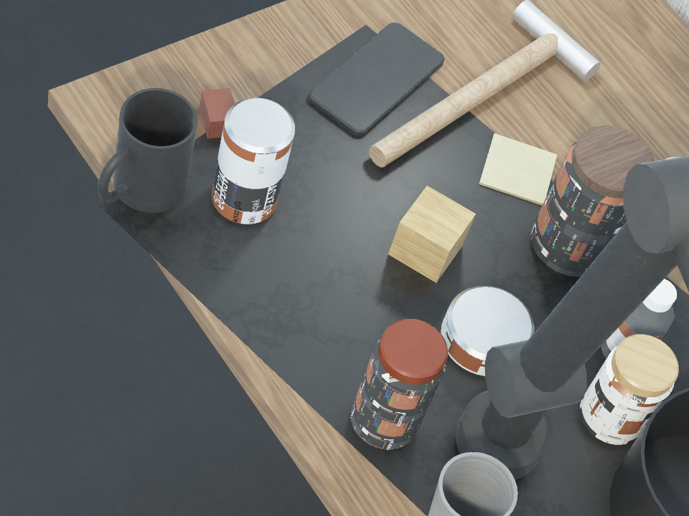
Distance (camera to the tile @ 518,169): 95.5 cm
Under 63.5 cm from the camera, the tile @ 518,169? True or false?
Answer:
False.
